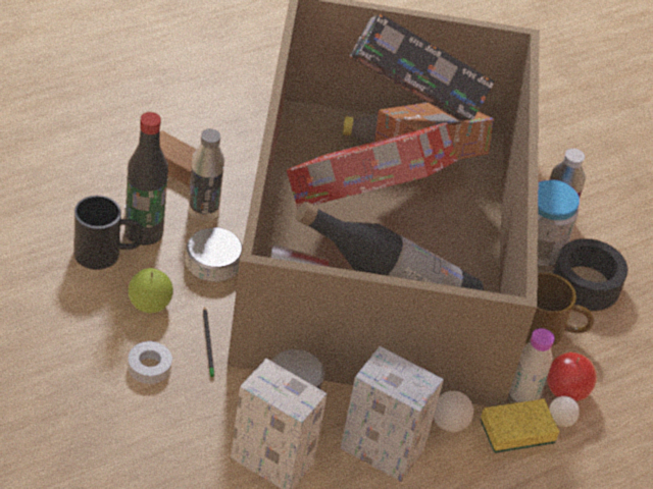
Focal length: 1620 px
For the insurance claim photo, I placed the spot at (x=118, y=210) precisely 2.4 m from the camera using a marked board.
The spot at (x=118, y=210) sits 2.4 m from the camera.
